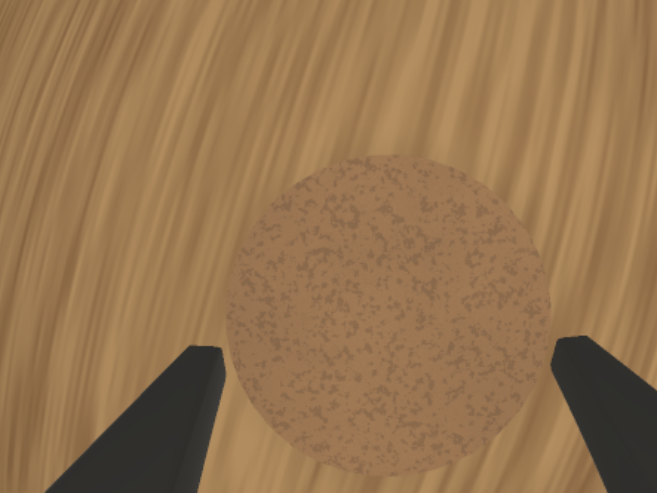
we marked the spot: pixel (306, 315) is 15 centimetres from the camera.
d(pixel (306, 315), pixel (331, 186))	4 centimetres.
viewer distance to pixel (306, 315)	15 centimetres.
